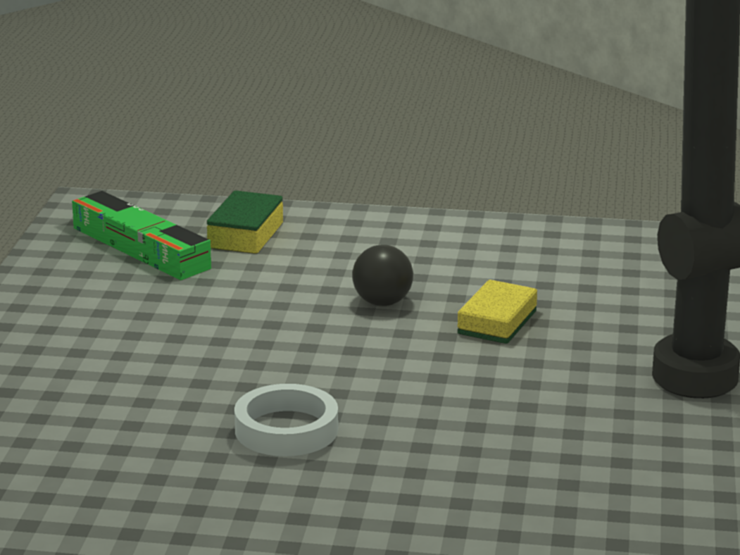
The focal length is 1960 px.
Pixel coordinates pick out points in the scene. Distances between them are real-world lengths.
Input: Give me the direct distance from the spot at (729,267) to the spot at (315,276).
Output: 0.5 metres.
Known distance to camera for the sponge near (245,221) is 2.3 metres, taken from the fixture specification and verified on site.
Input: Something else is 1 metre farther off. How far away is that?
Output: 3.3 metres.
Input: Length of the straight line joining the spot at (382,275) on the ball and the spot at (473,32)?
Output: 3.3 metres.
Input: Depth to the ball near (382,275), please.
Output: 2.1 metres.
